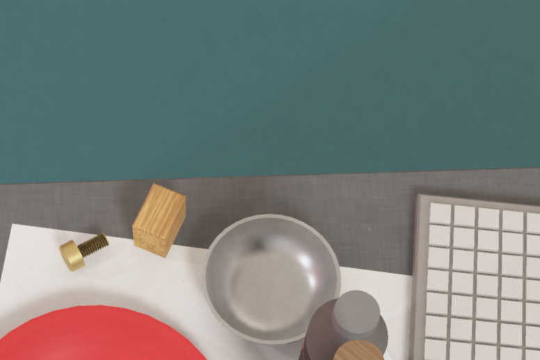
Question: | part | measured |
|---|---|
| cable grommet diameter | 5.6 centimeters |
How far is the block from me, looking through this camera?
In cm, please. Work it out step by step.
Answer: True size ≈ 5.2 cm
Opposite edges: (145, 249), (173, 191)
Size in pixels = sqrt((173 - 145)^2 + (249 - 191)^2) = 64 px
Focal length ≈ 1270 px
Distance = focal length * true size / size in pixels = 1270 * 5.2 / 64 = 103.2 cm
